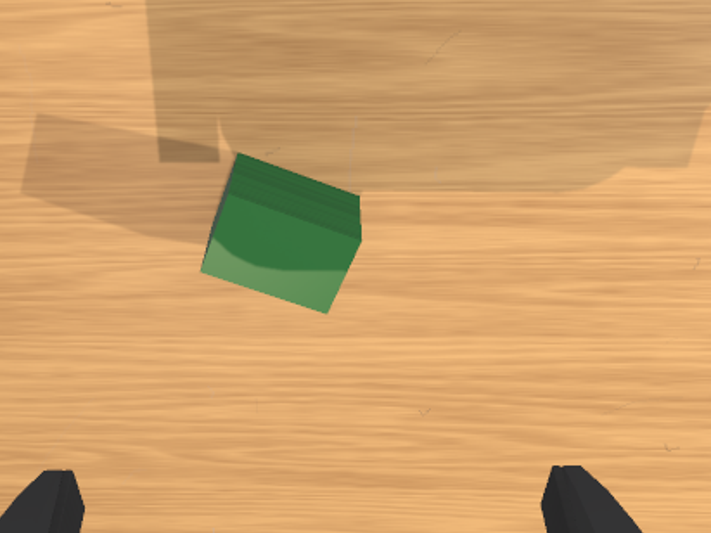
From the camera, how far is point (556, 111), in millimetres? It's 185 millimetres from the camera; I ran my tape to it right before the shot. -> 185
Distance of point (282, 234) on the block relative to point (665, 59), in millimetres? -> 84
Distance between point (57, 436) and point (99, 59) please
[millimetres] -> 106
